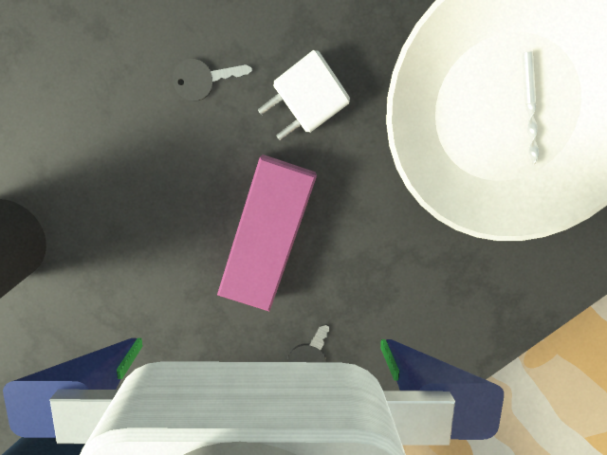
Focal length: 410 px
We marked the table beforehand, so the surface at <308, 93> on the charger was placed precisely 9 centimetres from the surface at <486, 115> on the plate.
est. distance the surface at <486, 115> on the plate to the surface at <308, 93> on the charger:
9 centimetres
